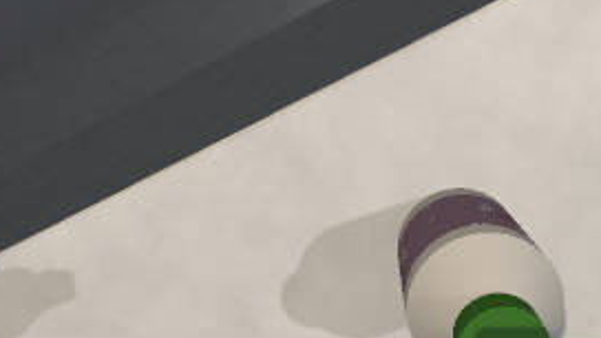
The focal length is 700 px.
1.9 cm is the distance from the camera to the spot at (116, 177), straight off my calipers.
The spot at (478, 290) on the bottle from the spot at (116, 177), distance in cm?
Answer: 114.8 cm
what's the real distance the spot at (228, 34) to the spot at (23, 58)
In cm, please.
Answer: 36.3 cm
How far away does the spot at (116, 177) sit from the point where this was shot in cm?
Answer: Roughly 130.8 cm. The 1.9 cm figure must have the wrong number or unit.
